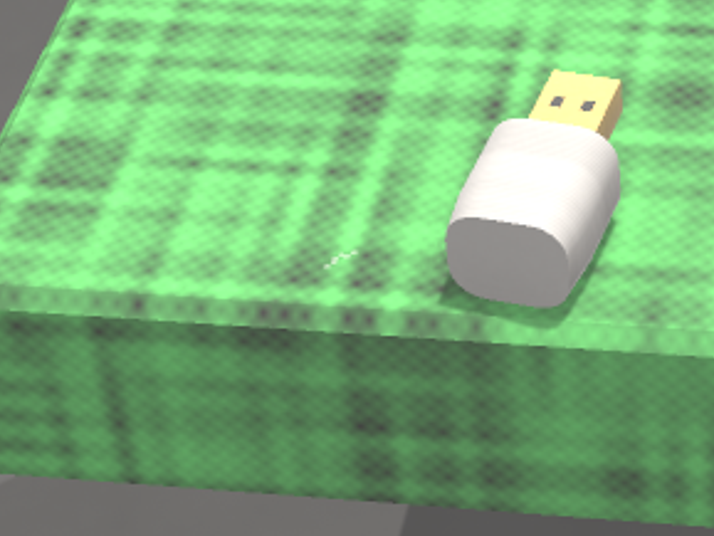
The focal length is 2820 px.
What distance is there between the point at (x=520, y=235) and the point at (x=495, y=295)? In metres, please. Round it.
0.01 m.

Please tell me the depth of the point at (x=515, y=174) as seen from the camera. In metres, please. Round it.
0.3 m.

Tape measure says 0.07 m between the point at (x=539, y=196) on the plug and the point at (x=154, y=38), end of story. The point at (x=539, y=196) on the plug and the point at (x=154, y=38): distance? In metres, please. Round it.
0.07 m.

